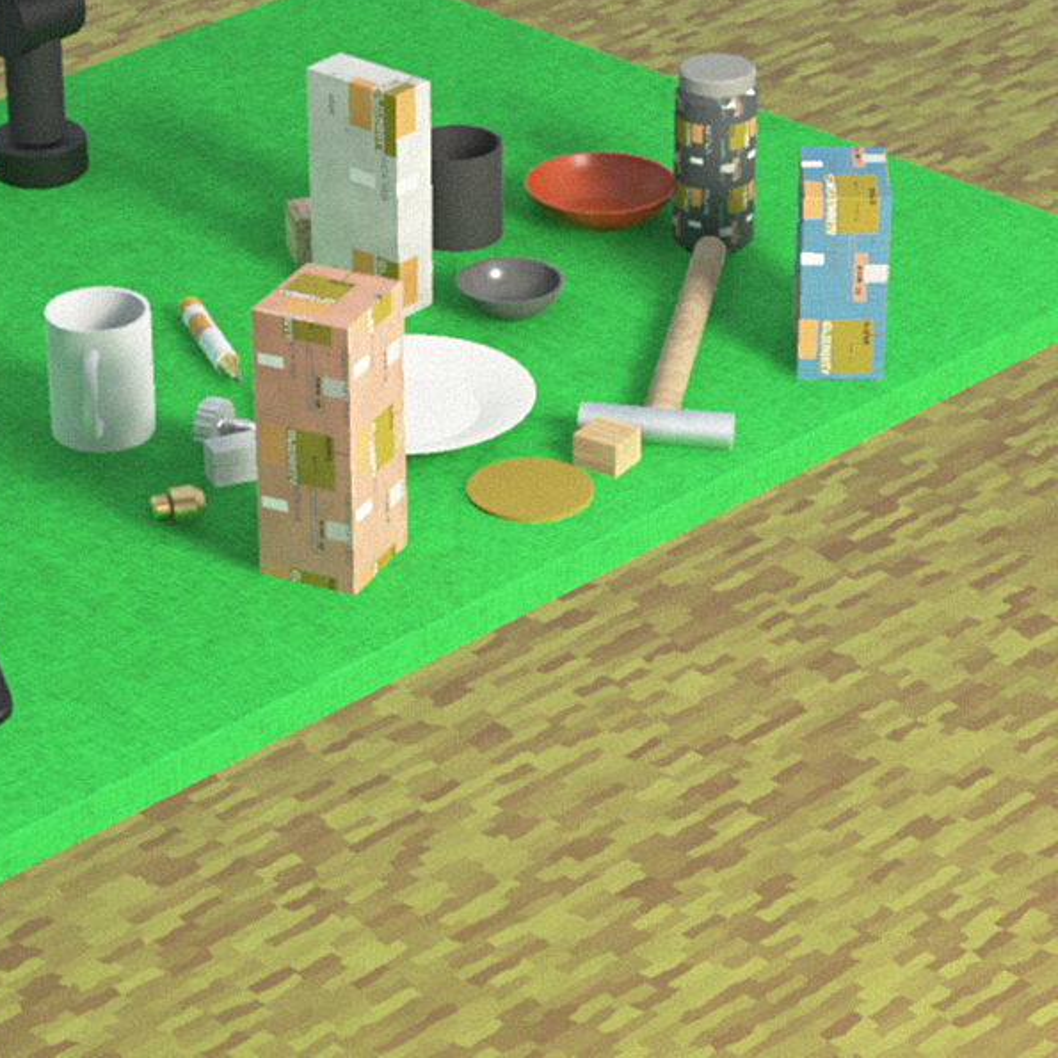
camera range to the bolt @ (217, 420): 290 cm
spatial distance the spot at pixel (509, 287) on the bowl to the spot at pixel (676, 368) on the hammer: 21 cm
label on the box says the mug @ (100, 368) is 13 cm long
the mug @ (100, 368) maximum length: 13 cm
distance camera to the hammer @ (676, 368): 319 cm
